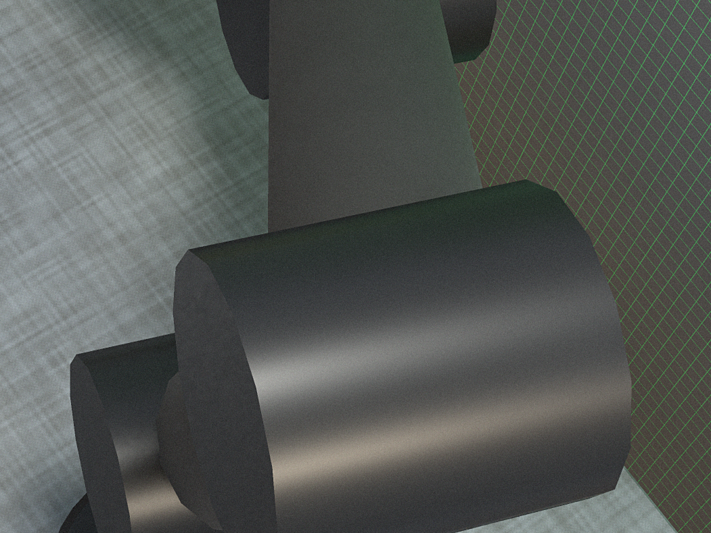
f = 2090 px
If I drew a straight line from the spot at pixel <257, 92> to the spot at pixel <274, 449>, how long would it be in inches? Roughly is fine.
14 inches
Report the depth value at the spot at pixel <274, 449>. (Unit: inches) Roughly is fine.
18 inches
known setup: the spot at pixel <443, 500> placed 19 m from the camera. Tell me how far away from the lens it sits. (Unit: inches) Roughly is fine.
I think there's been a mix-up: it looks like 19 inches, not 19 m.
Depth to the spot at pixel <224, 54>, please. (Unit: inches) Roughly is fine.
39 inches
